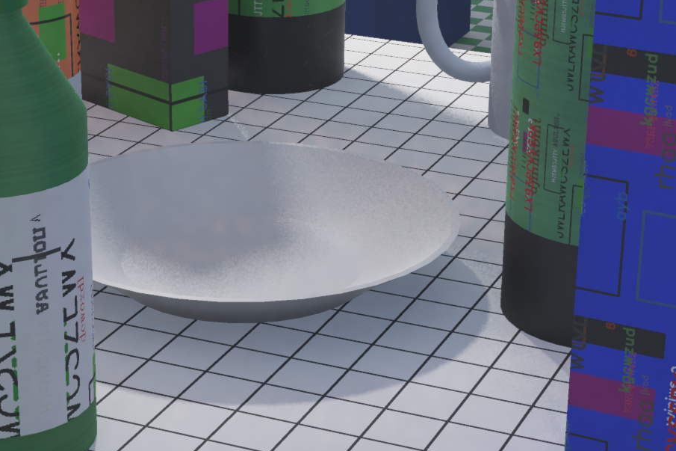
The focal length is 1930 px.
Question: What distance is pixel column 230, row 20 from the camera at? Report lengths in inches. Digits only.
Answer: 37.8

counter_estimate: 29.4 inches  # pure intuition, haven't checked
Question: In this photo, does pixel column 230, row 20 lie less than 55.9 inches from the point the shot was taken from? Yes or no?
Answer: yes

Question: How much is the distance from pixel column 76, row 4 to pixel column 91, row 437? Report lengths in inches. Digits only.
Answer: 11.2

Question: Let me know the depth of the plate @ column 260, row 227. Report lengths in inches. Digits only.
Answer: 31.2

